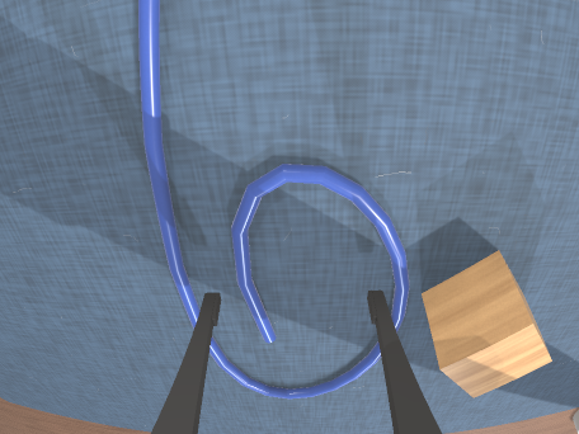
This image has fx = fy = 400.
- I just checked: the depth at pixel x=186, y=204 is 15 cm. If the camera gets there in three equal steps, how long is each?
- That comes to 5 cm.
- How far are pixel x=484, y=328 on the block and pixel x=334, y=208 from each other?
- I get 7.8 cm.
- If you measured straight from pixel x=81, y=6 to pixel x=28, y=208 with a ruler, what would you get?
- I get 9.7 cm.
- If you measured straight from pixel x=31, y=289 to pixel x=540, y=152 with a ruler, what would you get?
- It comes to 25.9 cm.
